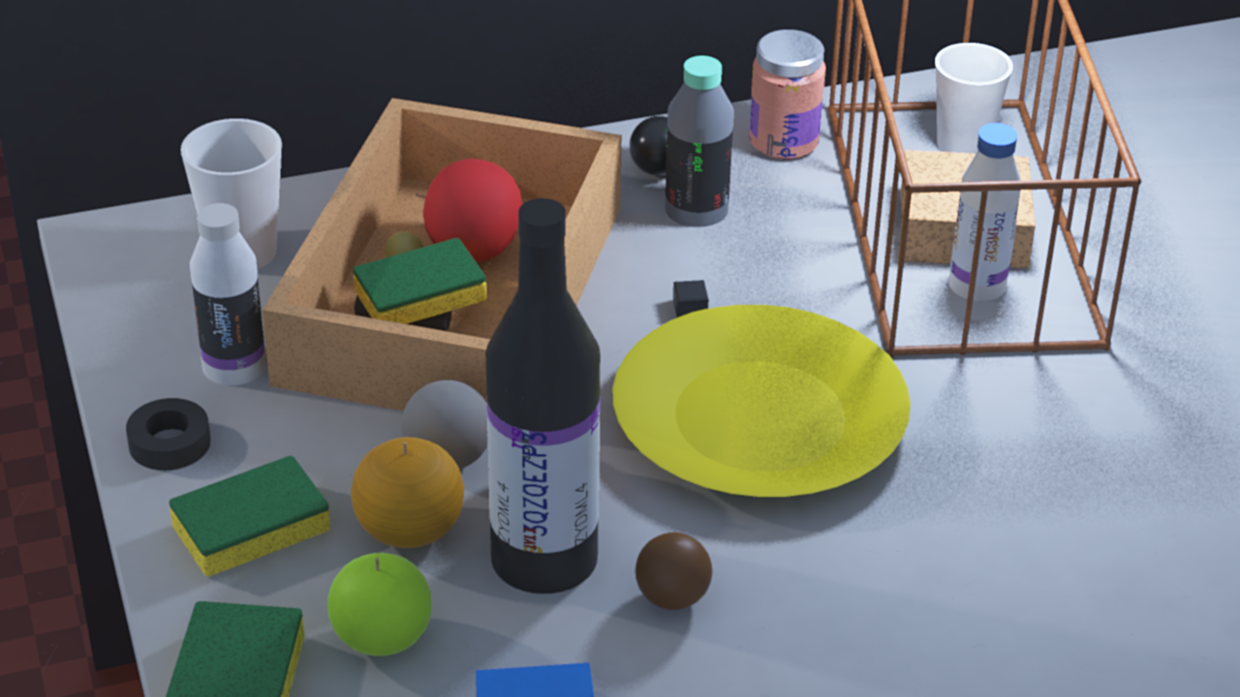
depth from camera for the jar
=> The depth of the jar is 6.7 feet.
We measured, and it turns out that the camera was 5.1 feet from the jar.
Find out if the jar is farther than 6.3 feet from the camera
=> no
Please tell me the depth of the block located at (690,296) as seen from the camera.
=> The block located at (690,296) is at a depth of 4.8 feet.
